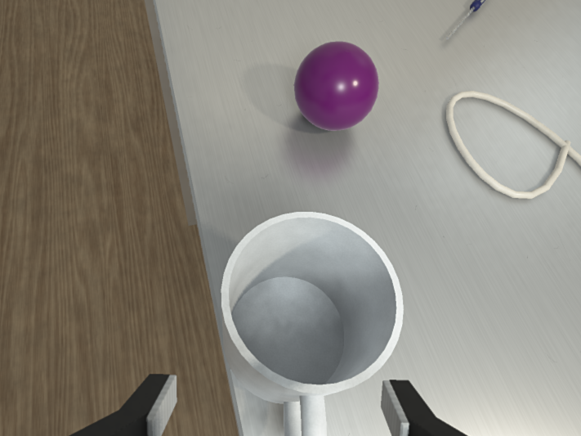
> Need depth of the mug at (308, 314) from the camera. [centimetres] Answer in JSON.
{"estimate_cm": 23}
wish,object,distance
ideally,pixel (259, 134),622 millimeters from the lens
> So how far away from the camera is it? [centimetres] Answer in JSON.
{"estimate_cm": 30}
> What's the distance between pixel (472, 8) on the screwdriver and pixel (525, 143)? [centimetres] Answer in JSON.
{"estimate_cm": 19.9}
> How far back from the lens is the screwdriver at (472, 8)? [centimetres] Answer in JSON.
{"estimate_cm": 43.4}
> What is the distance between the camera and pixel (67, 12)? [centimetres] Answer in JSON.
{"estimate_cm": 159.6}
